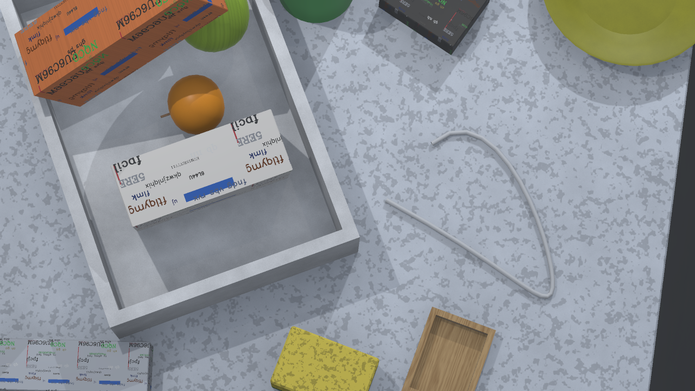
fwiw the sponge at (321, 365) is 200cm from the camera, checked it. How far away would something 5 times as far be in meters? 10
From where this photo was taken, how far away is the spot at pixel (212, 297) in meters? 2.02
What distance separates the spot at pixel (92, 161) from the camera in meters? 2.1
